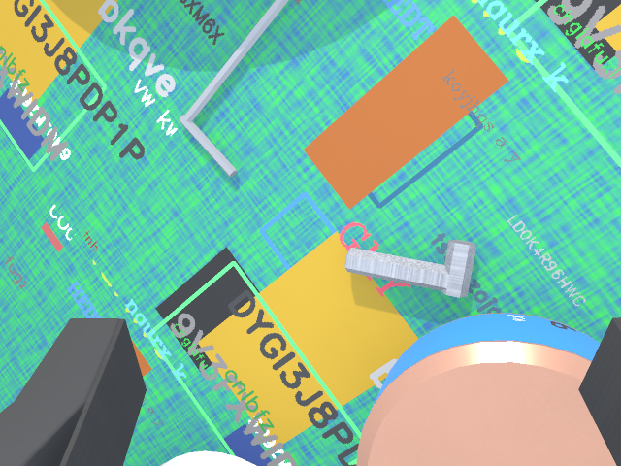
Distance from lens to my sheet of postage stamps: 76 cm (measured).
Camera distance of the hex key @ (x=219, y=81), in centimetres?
17.9

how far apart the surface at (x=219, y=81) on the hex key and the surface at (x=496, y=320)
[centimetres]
11.9

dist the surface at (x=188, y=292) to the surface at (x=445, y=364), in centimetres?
10.4

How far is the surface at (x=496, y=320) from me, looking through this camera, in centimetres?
14.9

